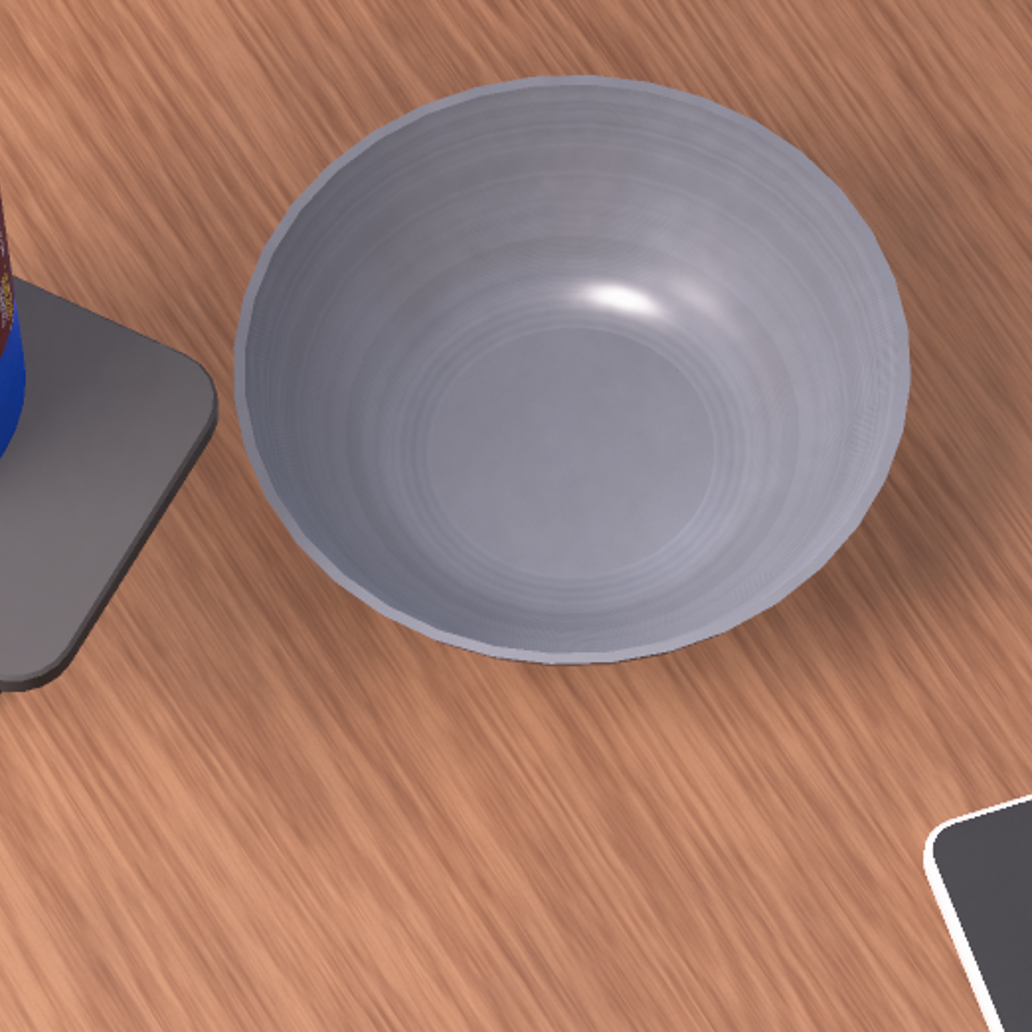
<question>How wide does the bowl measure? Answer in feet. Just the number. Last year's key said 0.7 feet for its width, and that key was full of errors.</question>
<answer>0.6</answer>
